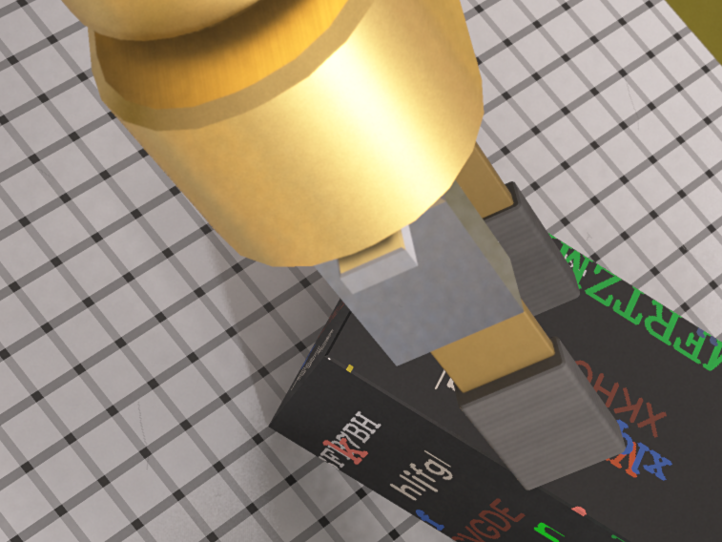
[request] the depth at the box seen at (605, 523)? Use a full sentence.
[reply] In camera coordinates, the box seen at (605, 523) has a depth of 66.3cm.
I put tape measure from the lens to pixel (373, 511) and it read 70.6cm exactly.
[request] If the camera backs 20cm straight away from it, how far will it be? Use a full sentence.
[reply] Going by the figure you gave, it's 90.6cm.
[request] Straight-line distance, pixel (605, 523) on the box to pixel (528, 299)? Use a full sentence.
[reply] The 3D distance between pixel (605, 523) on the box and pixel (528, 299) comes to 22.2cm.
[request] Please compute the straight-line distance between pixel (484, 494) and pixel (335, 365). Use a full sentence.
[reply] As the crow flies, pixel (484, 494) to pixel (335, 365) is 7cm.
